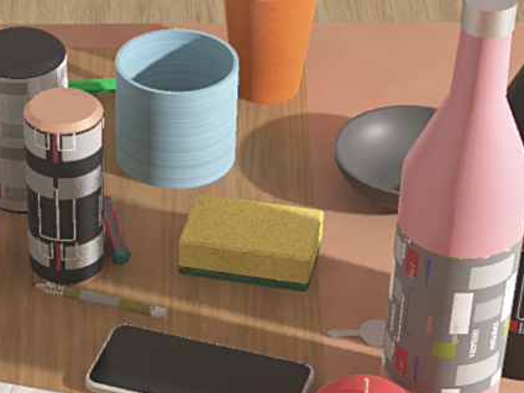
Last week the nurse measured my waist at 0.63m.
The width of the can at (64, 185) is 0.05m.
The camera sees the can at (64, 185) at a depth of 1.36m.
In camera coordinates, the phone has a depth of 1.33m.
